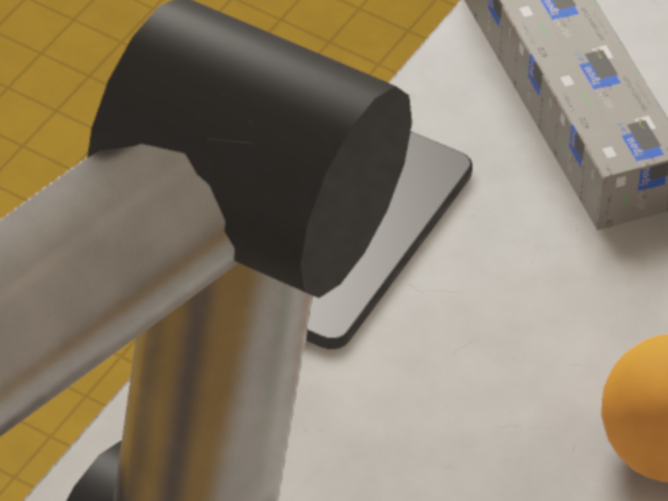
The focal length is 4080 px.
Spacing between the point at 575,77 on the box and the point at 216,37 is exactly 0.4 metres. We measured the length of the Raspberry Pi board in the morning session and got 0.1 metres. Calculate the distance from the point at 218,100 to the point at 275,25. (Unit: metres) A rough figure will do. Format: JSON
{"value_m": 1.5}

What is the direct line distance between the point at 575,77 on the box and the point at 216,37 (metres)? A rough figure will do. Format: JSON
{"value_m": 0.4}

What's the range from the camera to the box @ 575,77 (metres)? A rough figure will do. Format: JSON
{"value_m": 1.6}

